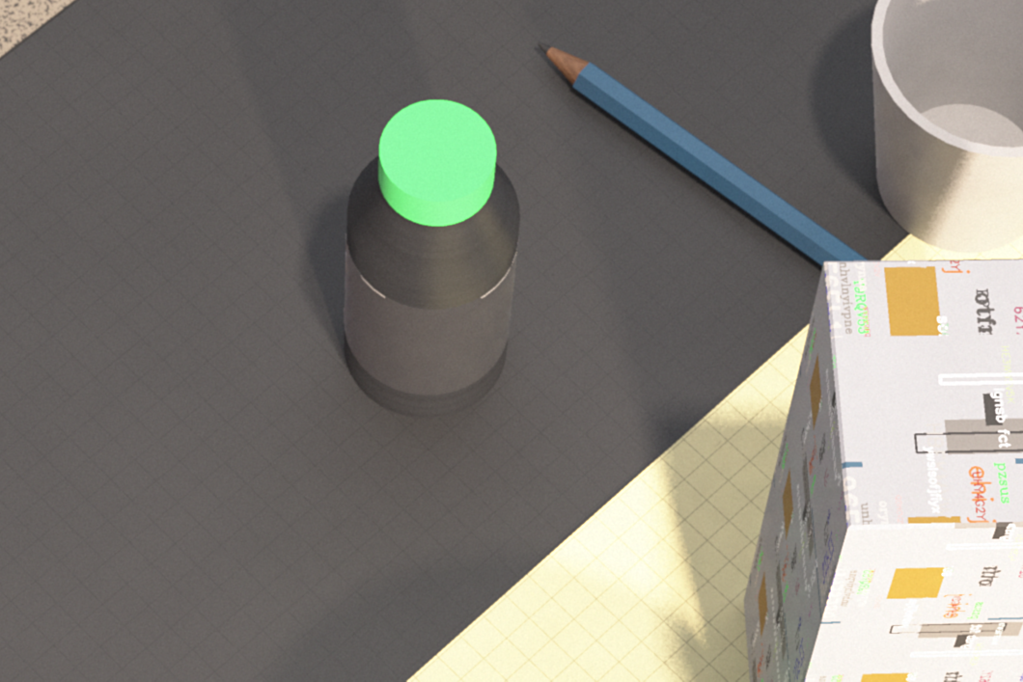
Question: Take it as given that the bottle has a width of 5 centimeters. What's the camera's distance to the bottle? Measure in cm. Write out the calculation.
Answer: Real span = 5.0 cm (given)
Edge pixels: (345, 254), (516, 264)
Apparent span = sqrt((516 - 345)**2 + (264 - 254)**2) = 171 px
Focal length ~ 4300 px
Depth = focal length * real span / apparent span = 4300 * 5.0 / 171 = 125.7 cm
